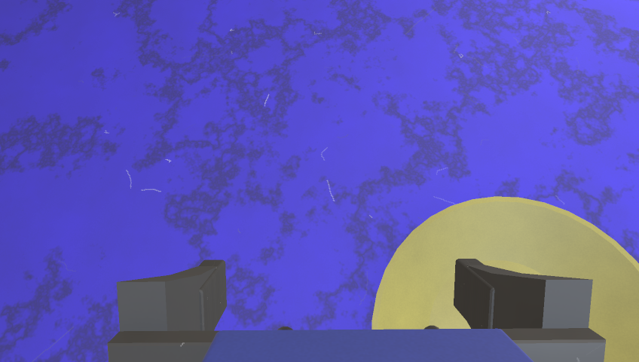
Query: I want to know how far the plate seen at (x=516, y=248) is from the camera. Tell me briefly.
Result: About 20.7 centimetres.
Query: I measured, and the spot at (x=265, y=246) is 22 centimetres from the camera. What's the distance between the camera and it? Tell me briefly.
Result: 22 centimetres.
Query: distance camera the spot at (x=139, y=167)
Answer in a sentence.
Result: That's 24.1 centimetres.
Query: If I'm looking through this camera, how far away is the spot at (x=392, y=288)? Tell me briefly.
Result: Depth: 19 centimetres.
